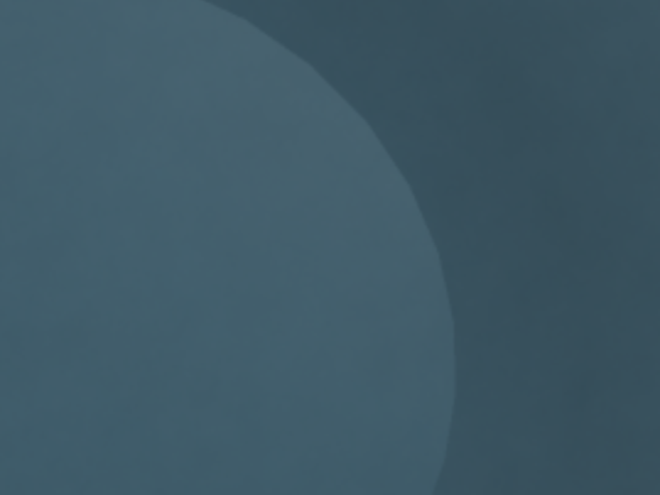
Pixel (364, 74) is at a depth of 5.8 inches.
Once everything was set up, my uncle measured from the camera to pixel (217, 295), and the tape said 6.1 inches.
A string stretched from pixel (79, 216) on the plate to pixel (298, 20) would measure 1.5 inches.
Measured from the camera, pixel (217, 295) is 6.1 inches away.
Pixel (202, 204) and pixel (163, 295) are 0.6 inches apart.
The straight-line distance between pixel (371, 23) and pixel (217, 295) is 1.7 inches.
